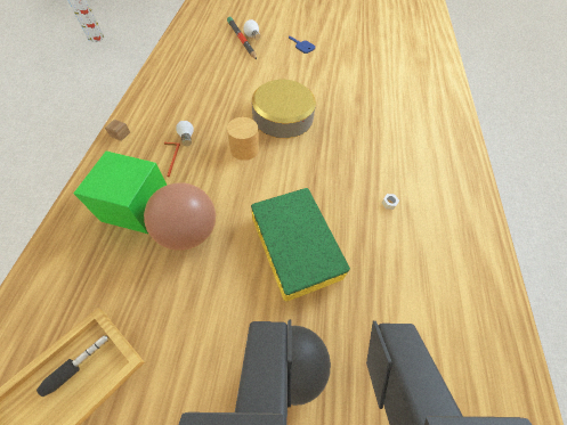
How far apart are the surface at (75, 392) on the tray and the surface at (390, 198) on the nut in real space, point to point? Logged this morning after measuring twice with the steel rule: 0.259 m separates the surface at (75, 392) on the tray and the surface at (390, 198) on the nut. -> 0.259 m
